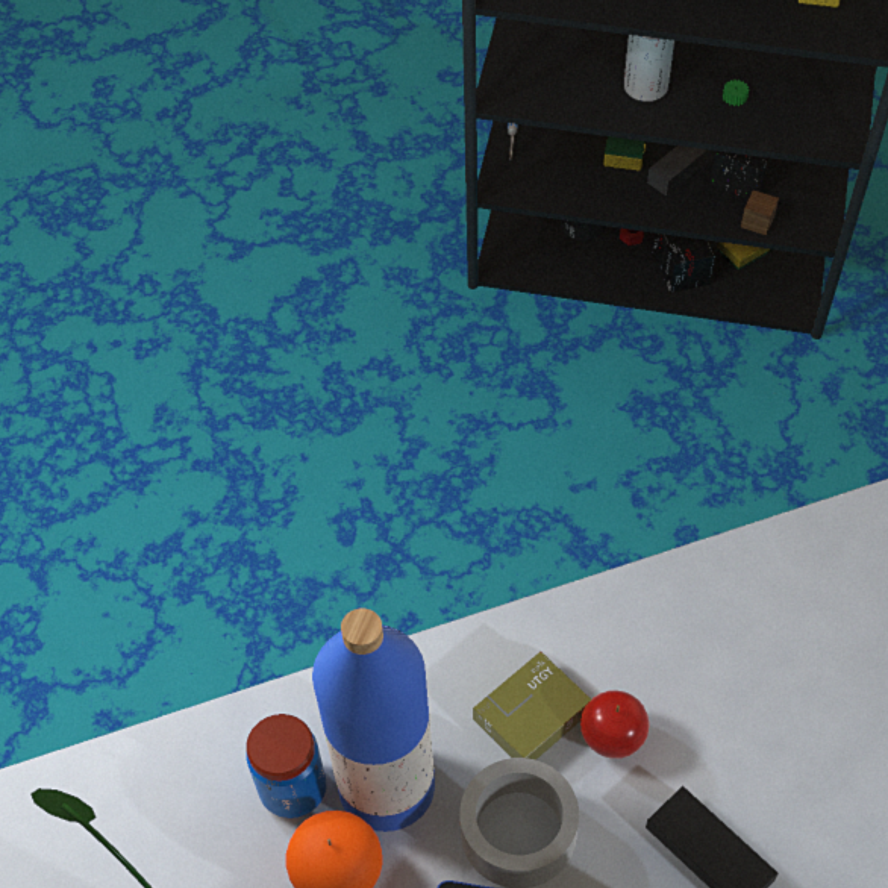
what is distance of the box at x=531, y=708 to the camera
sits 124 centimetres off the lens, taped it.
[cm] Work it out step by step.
Depth = 124.0 cm (as stated)
No estimate is needed, so the answer is 124.0 cm.
